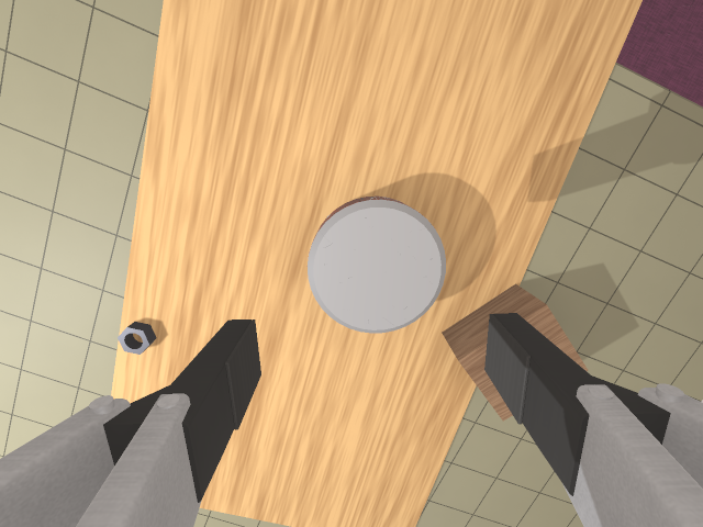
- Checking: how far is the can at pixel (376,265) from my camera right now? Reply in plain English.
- About 21 centimeters.
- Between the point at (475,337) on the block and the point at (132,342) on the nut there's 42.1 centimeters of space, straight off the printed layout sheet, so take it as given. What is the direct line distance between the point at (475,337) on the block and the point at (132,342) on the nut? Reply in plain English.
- 42.1 centimeters
